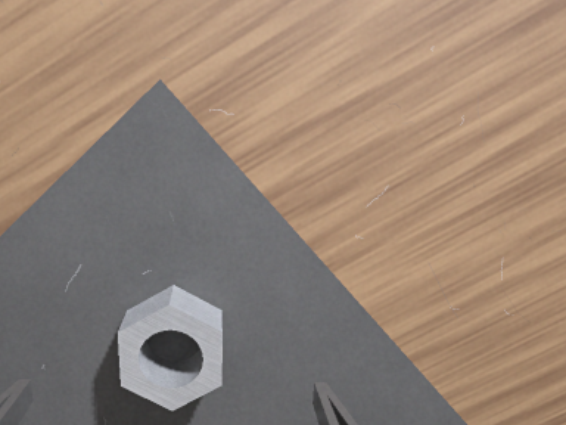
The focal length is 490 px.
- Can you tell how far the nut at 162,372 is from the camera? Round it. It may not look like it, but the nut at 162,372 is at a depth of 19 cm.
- 19 cm
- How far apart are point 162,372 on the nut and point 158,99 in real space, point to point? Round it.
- about 11 cm
